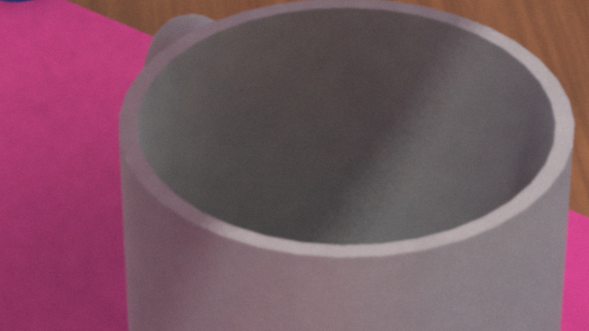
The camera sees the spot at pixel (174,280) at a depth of 0.44m.
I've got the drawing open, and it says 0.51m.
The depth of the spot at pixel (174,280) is 0.51m.
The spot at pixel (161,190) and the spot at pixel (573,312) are 0.16m apart.
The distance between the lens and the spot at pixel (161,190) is 0.51m.
